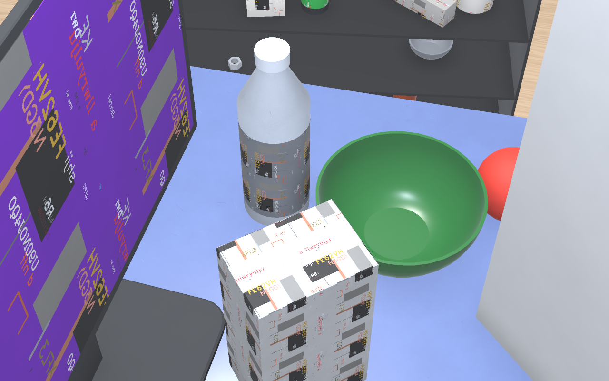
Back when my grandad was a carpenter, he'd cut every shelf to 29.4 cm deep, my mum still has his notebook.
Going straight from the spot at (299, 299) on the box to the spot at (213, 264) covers 24.5 cm.
